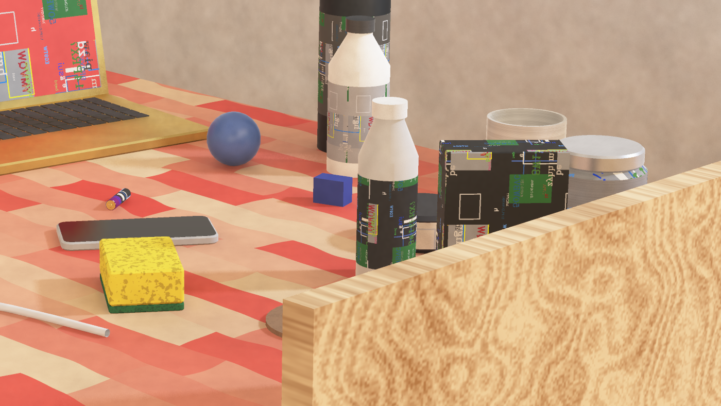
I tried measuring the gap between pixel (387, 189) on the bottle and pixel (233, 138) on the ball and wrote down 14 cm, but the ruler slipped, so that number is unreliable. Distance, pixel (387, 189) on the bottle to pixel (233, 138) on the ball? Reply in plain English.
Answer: Roughly 40 cm.
